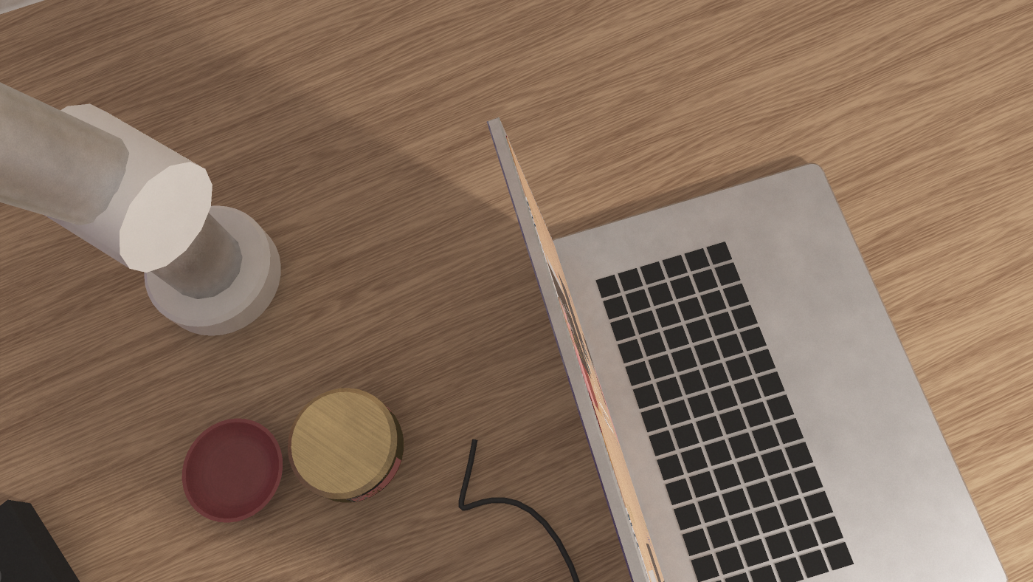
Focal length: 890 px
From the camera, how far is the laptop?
Seen from the camera, the laptop lies at a depth of 685 mm.
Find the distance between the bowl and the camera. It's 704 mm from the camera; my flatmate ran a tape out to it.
The bowl sits 704 mm from the camera.
